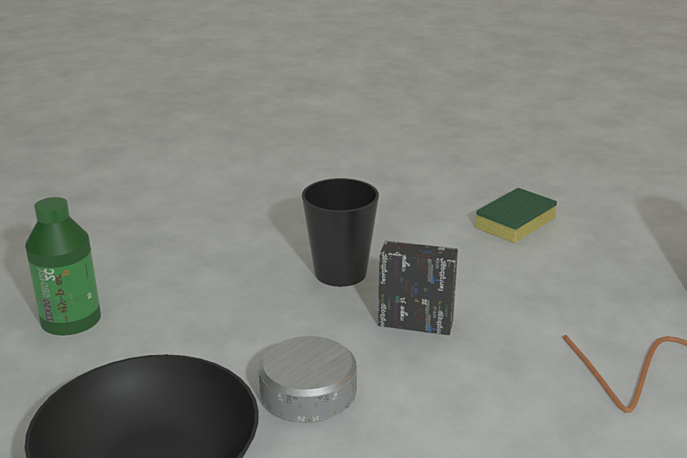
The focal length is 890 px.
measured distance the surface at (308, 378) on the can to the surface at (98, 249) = 382 mm
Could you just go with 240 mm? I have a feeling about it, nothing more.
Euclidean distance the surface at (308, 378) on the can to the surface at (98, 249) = 382 mm
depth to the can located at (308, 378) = 747 mm
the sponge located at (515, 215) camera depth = 1036 mm
